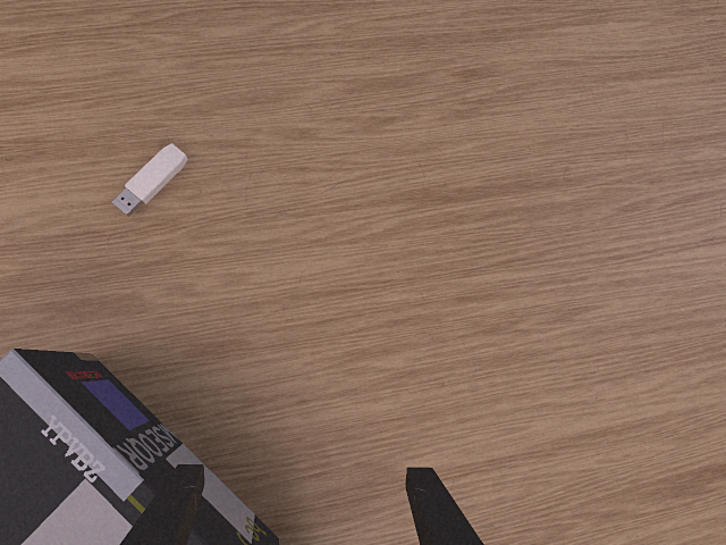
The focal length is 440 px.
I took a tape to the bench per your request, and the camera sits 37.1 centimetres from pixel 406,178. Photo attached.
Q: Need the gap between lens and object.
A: 37.1 centimetres
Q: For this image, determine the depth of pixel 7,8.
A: roughly 33.1 centimetres
